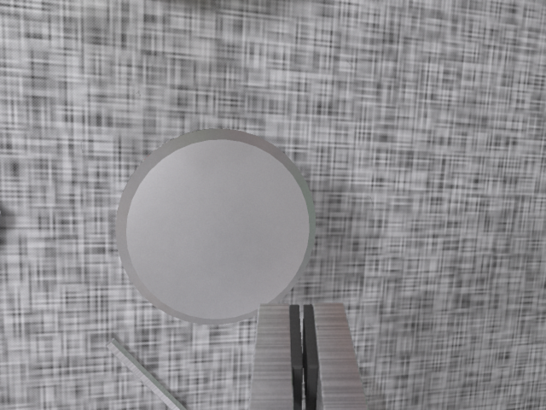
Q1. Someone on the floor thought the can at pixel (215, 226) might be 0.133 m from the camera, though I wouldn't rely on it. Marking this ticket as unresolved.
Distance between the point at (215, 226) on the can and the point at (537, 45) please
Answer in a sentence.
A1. The point at (215, 226) on the can and the point at (537, 45) are 0.282 m apart.

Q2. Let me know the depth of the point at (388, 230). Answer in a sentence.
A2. The point at (388, 230) is at a depth of 0.288 m.

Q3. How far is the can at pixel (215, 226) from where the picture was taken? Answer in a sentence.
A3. The can at pixel (215, 226) has a depth from the camera of 0.149 m.

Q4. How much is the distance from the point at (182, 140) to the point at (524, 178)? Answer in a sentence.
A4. In the real scene, the point at (182, 140) and the point at (524, 178) are separated by 0.272 m, point to point.

